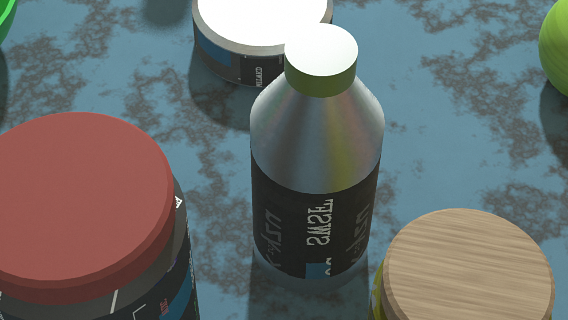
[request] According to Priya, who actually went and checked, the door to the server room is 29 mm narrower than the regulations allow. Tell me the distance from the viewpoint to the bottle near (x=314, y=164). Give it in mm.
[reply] Estimated at 405 mm.
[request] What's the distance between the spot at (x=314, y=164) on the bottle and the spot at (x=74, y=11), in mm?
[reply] Roughly 273 mm.
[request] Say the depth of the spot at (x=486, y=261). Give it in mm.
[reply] 361 mm from the camera.
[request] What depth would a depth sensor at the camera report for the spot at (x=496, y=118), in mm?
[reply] Estimated at 560 mm.
